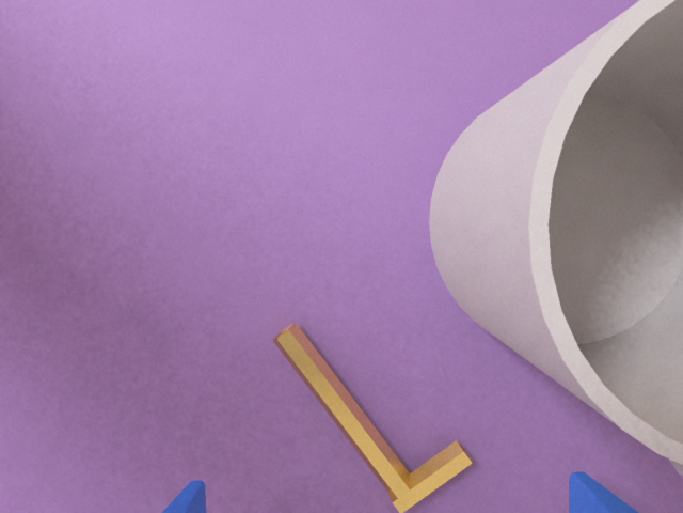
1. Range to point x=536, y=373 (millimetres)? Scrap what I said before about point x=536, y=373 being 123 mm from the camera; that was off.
Maybe 165 mm.
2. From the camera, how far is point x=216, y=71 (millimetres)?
It's roughly 156 mm from the lens.
